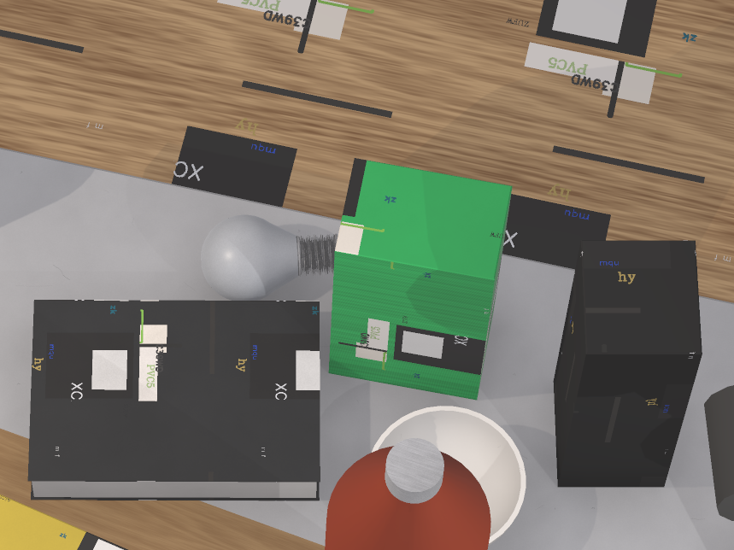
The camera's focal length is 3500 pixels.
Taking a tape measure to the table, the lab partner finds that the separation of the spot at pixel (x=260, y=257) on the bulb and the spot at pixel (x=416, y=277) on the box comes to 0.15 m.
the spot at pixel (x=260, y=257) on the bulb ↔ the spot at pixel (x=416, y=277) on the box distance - 0.15 m
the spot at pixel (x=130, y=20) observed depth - 2.93 m
